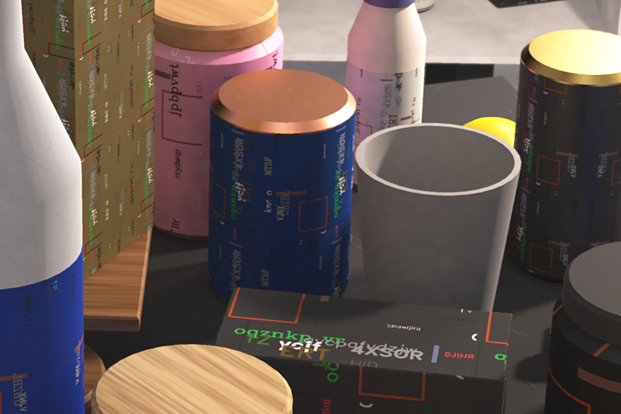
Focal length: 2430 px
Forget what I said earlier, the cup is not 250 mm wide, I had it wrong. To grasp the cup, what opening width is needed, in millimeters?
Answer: 72 mm.
